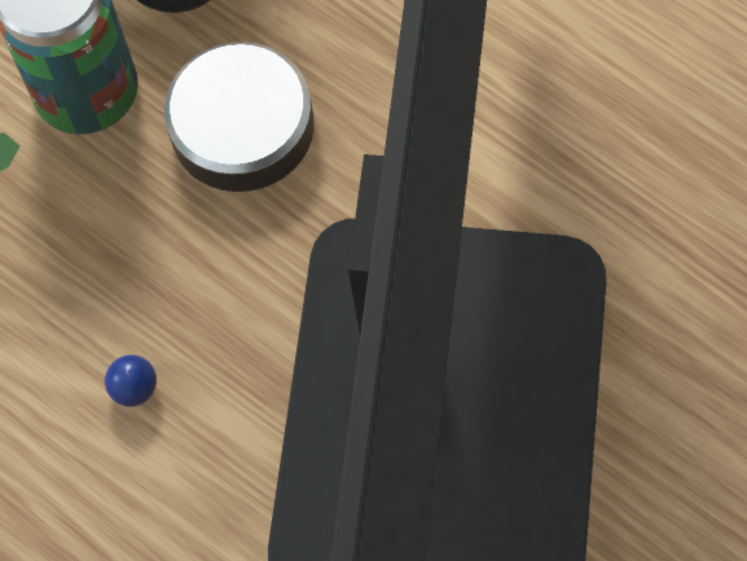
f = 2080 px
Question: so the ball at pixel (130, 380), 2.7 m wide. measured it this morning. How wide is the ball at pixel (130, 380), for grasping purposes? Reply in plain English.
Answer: It looks closer to 2.7 cm, so I'd double-check that 2.7 m.

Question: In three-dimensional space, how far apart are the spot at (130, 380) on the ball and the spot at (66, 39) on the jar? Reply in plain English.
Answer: Somewhere around 18.9 cm.

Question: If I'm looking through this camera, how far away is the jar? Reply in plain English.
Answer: Its depth is about 113.5 cm.

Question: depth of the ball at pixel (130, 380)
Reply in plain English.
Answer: 113.7 cm.

